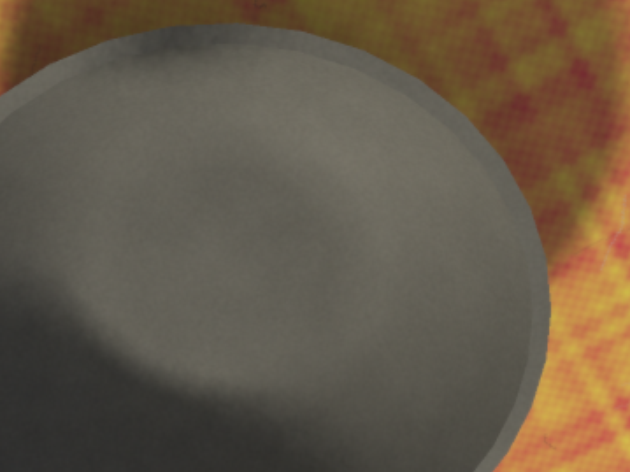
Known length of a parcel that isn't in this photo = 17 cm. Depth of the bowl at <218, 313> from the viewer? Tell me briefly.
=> Maybe 21 cm.
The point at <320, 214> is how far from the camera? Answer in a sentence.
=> That's 21 cm.
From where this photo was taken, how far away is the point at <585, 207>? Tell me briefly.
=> Somewhere near 21 cm.
